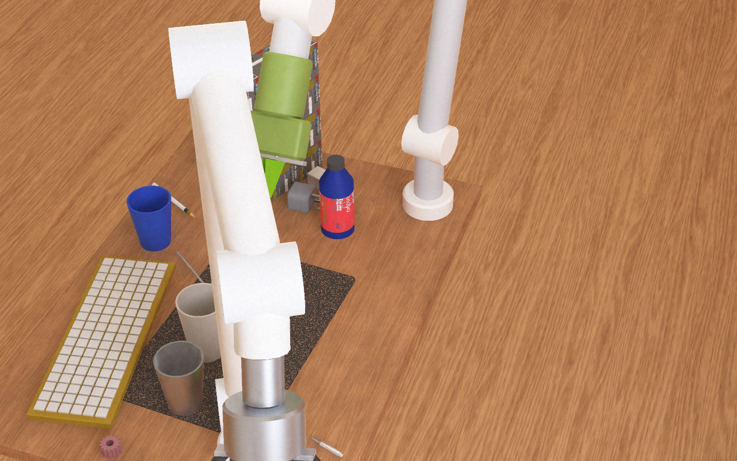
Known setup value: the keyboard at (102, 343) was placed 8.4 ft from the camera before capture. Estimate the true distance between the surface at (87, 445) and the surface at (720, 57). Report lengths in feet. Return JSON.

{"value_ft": 12.4}

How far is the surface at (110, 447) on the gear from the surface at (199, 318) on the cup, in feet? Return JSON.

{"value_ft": 1}

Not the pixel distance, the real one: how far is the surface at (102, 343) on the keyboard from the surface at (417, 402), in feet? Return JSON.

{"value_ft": 4.7}

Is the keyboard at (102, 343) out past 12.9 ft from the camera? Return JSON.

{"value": false}

